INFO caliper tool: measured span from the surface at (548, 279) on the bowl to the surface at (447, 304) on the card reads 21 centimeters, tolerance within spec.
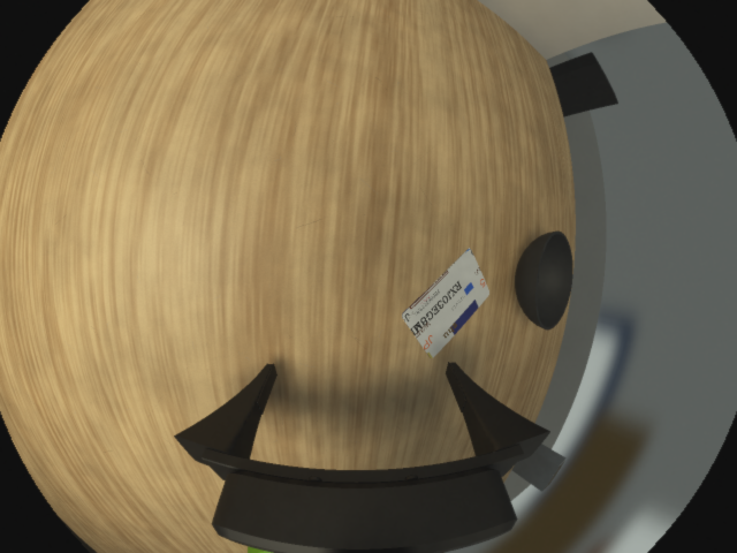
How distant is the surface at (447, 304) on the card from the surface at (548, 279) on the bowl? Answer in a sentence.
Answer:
The Euclidean distance from the surface at (548, 279) on the bowl to the surface at (447, 304) on the card measures 21 centimeters.
